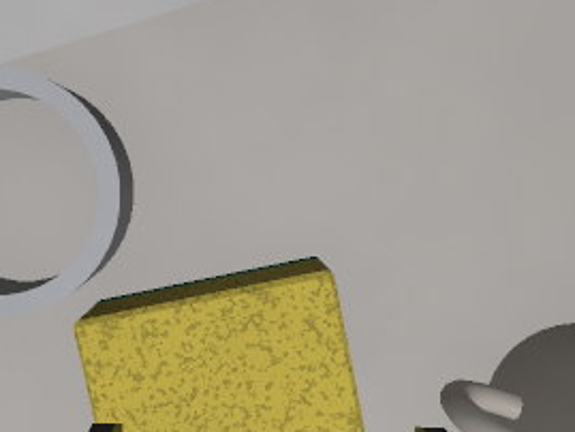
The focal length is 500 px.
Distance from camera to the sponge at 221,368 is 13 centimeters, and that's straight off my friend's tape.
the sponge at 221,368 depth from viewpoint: 13 centimeters
